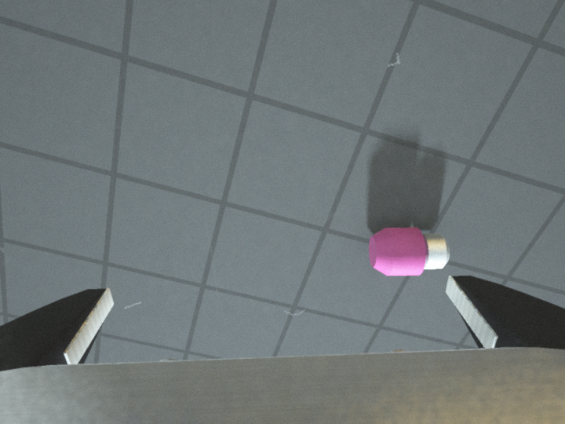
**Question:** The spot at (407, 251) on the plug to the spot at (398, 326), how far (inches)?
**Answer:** 2.9 in.

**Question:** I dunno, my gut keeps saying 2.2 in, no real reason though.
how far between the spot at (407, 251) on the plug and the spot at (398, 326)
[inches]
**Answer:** 2.9 in.

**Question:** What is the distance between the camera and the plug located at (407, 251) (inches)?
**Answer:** 6.7 in.

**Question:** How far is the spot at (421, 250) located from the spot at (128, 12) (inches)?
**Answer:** 6.4 in.

